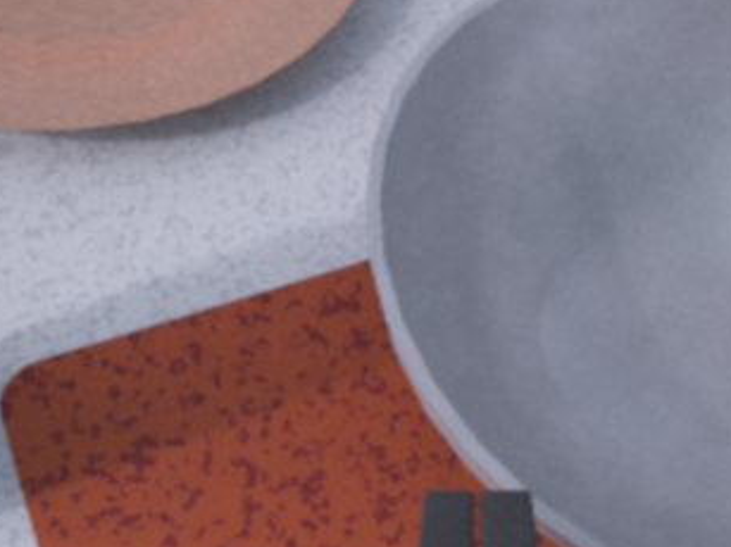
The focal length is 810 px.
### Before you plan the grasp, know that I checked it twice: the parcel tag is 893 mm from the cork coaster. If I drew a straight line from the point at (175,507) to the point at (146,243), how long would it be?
80 mm

